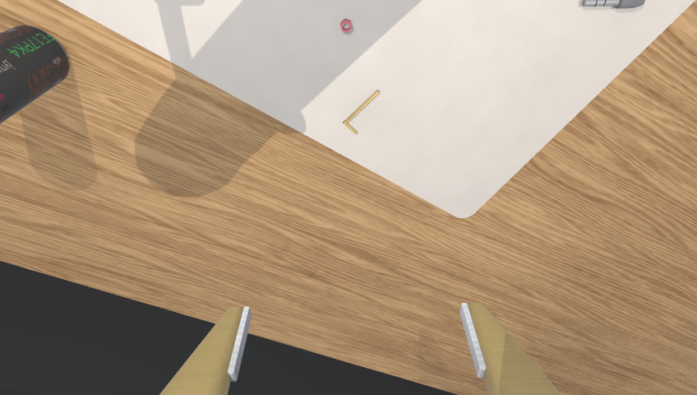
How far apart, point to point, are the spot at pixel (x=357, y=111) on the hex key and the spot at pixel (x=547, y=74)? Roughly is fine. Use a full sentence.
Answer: The straight-line distance between the spot at pixel (x=357, y=111) on the hex key and the spot at pixel (x=547, y=74) is 7 in.
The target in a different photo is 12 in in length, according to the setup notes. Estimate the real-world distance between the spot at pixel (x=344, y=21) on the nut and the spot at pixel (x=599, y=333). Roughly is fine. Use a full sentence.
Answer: As the crow flies, the spot at pixel (x=344, y=21) on the nut to the spot at pixel (x=599, y=333) is 24 in.
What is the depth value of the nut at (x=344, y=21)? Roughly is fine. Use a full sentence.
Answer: The distance between the lens and the nut at (x=344, y=21) is 14 in.
